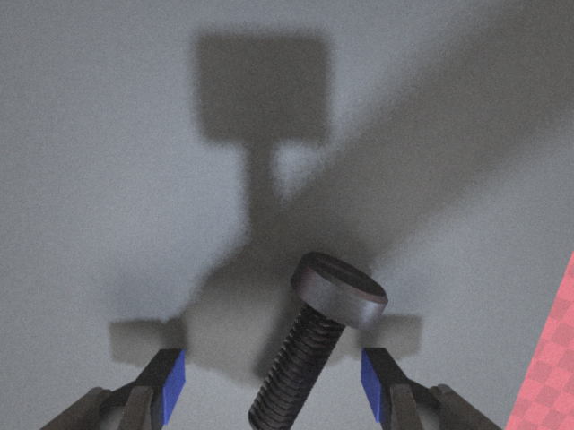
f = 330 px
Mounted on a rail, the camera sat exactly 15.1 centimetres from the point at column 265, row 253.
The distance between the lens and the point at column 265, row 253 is 15.1 centimetres.
